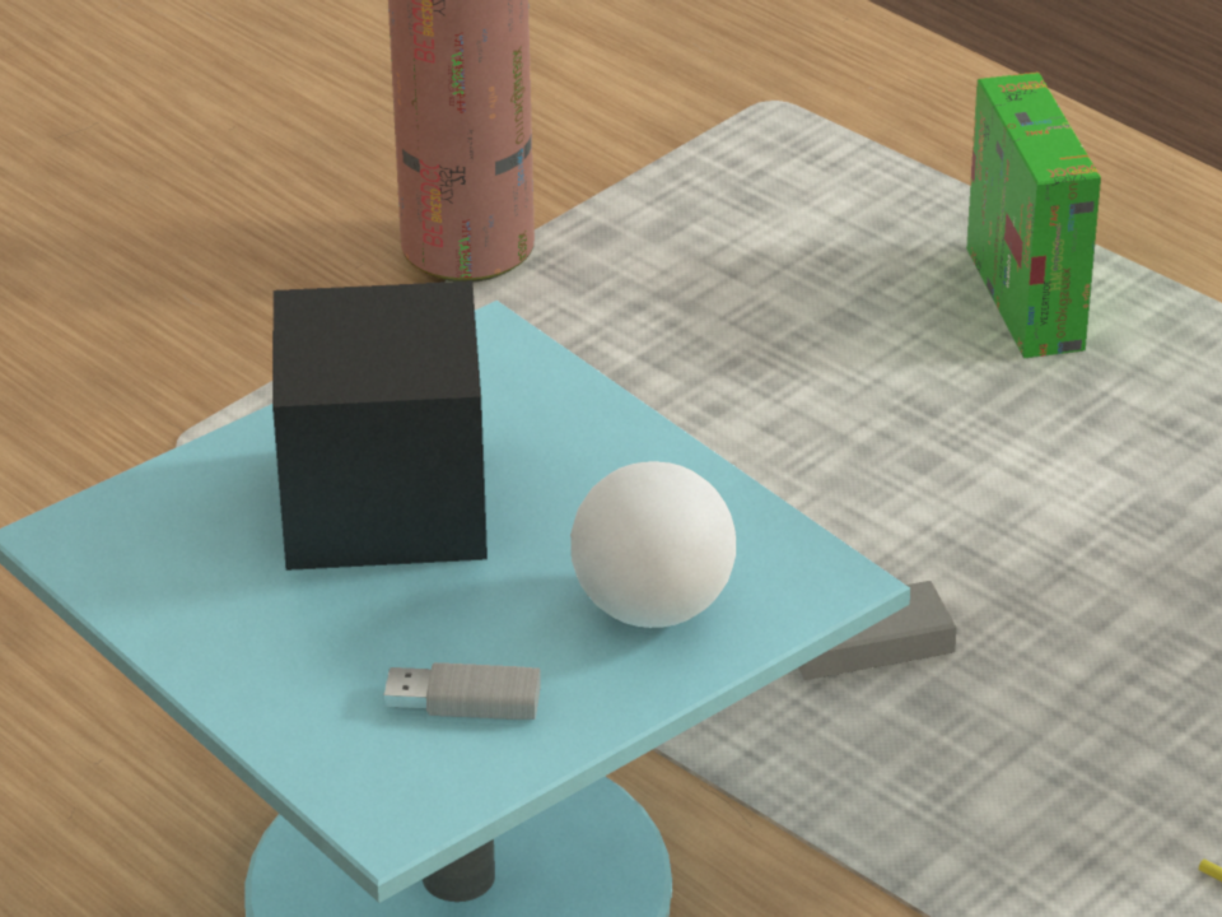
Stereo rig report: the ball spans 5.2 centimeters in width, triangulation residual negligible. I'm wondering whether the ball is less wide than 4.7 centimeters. No
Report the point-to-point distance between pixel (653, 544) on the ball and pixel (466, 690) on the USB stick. 7.4 centimeters
